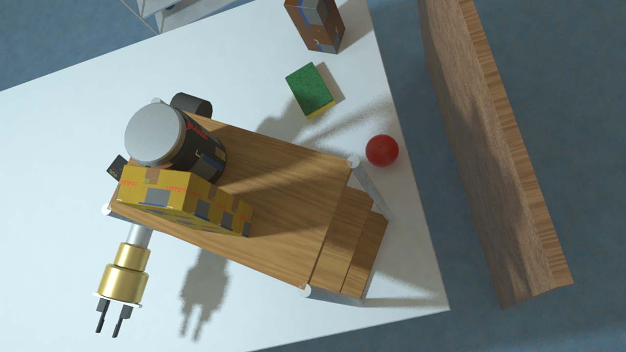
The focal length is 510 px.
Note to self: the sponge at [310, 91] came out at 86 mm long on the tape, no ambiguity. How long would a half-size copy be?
43 mm.
